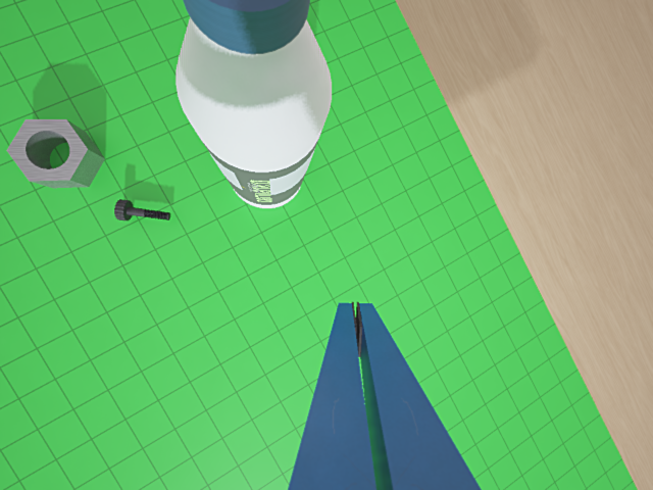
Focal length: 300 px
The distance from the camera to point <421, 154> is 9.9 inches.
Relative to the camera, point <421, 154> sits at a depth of 9.9 inches.
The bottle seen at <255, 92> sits 3.4 inches from the camera.
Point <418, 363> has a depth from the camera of 9.7 inches.
